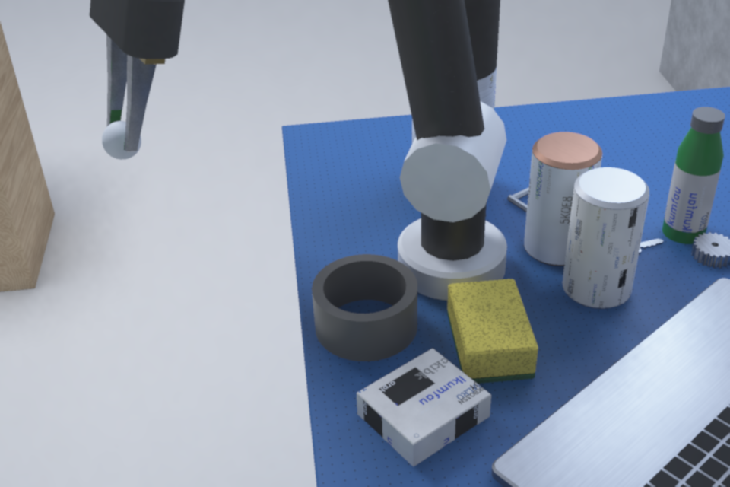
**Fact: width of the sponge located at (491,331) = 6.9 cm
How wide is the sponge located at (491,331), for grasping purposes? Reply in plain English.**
6.9 cm

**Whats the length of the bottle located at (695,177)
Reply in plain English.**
14.4 cm.

